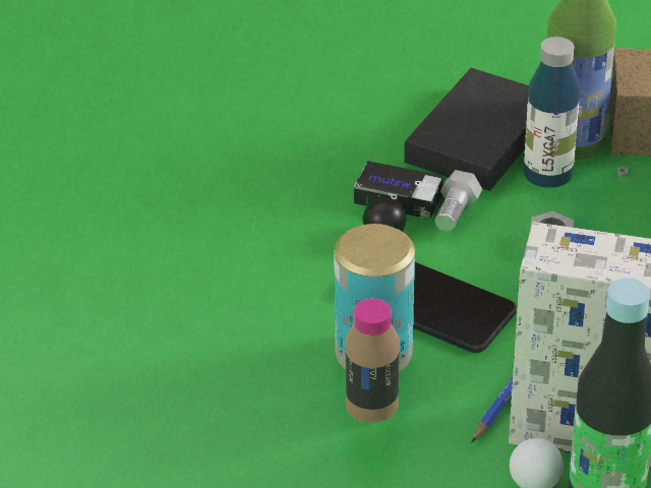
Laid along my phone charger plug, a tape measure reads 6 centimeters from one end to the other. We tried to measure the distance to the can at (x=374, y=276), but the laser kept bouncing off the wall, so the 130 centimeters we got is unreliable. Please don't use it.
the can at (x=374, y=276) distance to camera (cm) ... 166
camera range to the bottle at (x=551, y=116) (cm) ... 188
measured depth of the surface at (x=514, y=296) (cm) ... 181
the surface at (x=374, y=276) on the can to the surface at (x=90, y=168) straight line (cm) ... 42
